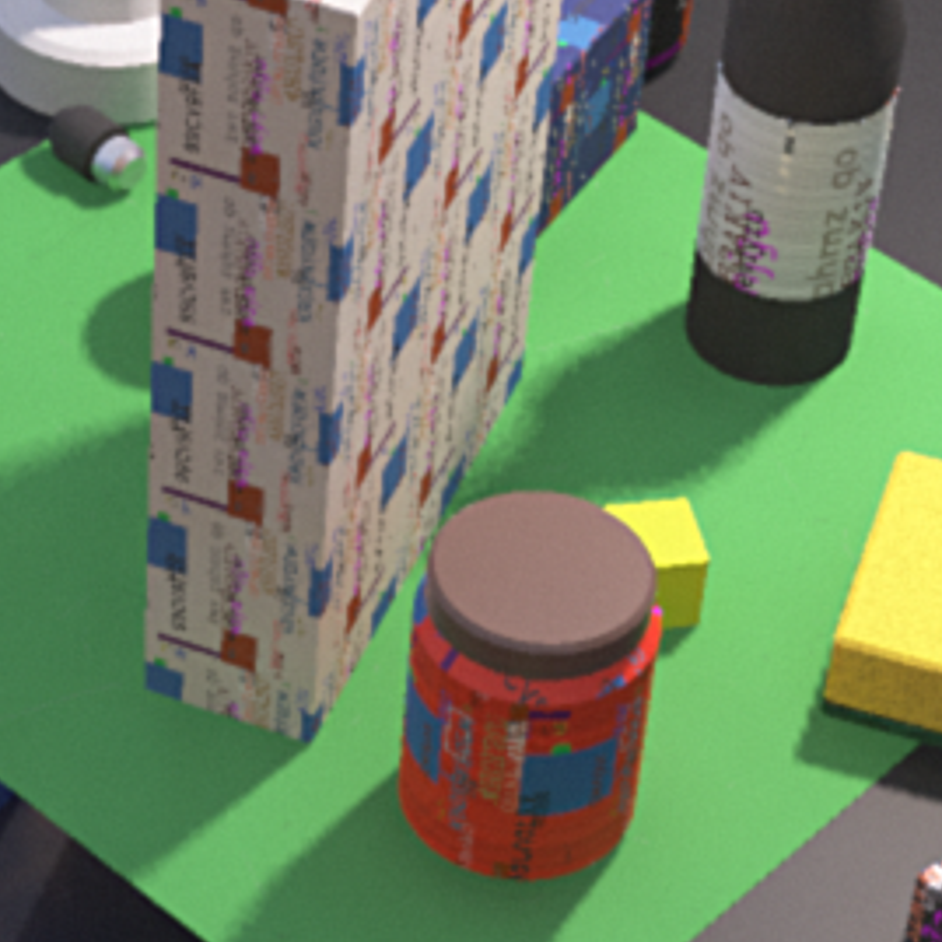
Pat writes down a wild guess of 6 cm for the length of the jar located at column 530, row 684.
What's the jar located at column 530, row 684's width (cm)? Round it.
7 cm
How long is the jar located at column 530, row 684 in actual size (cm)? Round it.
12 cm
